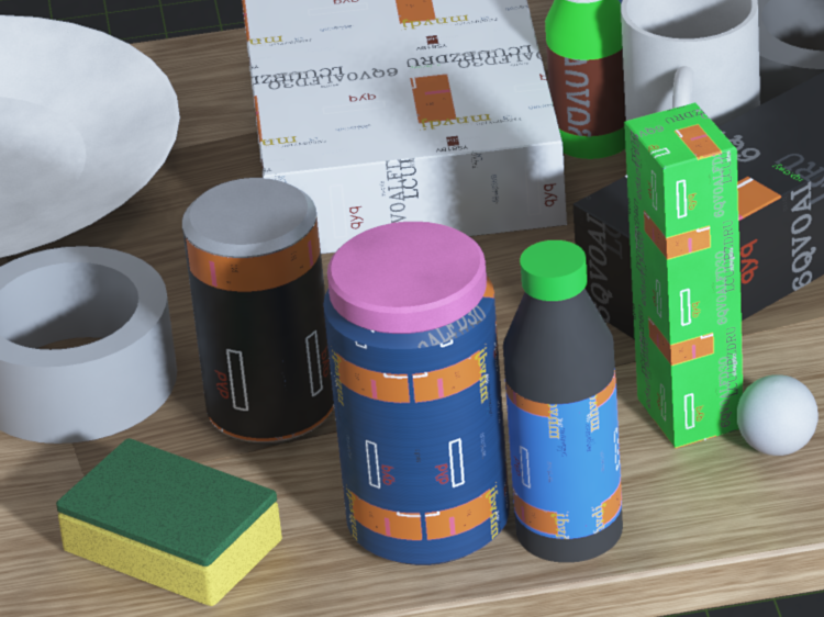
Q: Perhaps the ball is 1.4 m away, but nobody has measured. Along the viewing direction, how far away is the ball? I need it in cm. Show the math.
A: Real size ≈ 3.9 cm
Opposite edges: (737, 414), (816, 414)
Size in pixels = 816 - 737 = 79 px
Focal length ≈ 3680 px
Depth = focal length × real size / size in pixels = 3680 × 3.9 / 79 = 181.7 cm
